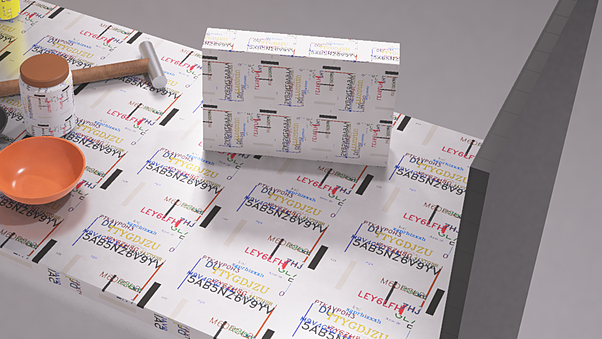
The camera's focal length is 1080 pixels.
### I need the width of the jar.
Around 0.08 metres, I'd say.

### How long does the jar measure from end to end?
That's around 0.13 metres.

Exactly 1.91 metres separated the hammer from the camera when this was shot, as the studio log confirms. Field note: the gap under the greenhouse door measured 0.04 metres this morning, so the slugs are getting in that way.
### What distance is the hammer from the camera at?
The camera is 1.91 metres from the hammer.

